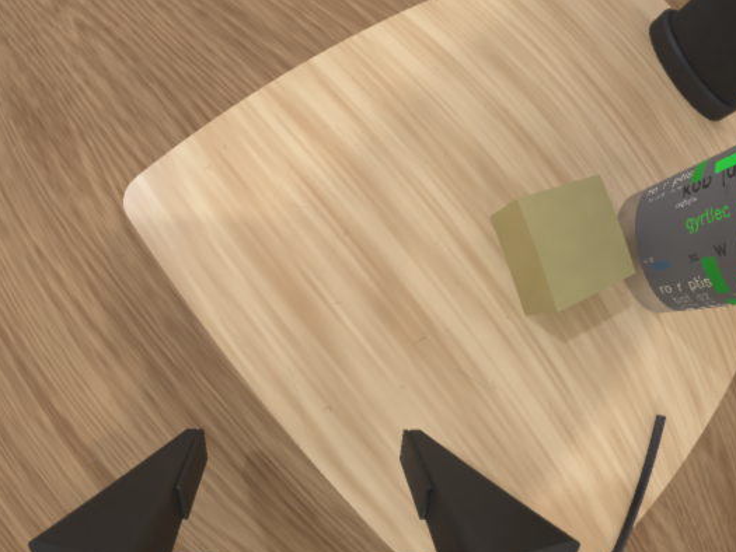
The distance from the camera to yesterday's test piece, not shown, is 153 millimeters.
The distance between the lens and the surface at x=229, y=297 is 146 millimeters.
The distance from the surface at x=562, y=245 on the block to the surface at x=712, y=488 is 214 millimeters.
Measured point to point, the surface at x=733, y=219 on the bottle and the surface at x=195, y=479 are 201 millimeters apart.
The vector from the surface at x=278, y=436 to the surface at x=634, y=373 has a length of 170 millimeters.
